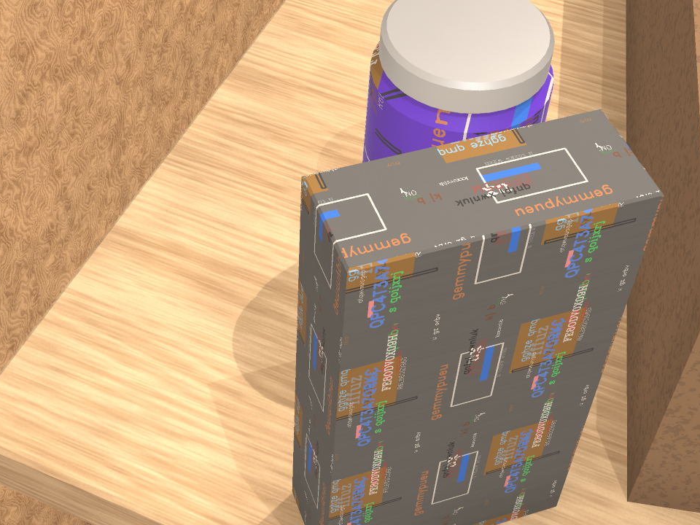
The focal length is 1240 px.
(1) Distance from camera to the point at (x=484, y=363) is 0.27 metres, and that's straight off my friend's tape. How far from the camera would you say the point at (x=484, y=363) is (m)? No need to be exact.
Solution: 0.27
